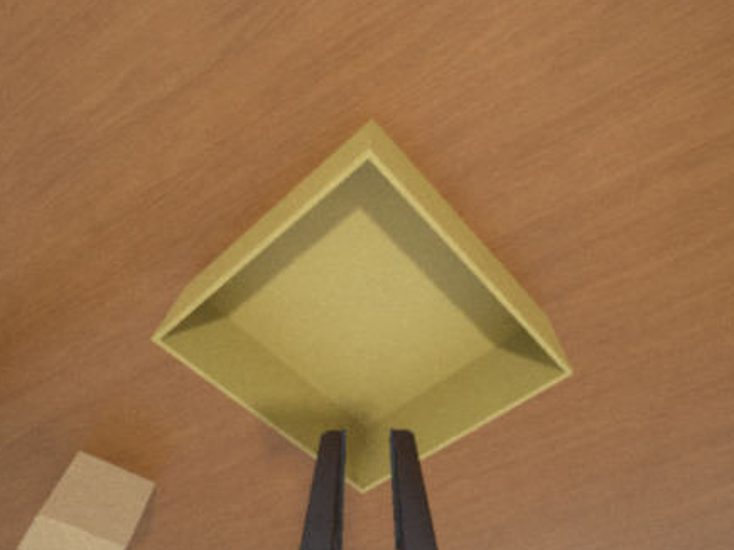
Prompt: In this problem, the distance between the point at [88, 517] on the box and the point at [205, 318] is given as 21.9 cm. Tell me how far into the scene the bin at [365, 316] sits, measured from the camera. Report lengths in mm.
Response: 377

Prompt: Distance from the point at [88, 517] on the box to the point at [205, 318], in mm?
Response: 219

